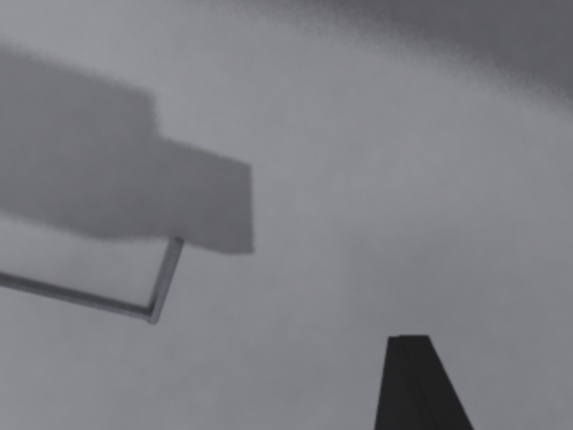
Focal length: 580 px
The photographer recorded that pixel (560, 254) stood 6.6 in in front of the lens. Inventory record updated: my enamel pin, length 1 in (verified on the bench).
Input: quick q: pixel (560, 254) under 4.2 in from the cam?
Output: no
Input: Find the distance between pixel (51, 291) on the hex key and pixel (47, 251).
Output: about 0.4 in
